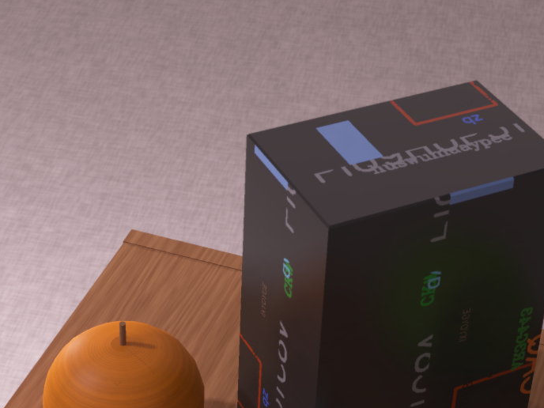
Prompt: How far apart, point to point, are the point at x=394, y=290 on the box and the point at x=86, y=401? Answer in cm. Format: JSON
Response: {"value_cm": 12.6}

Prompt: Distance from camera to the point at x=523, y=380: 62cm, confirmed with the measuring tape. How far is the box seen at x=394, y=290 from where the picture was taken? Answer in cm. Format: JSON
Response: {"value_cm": 55.5}

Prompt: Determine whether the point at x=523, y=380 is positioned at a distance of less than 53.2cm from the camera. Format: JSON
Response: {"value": false}

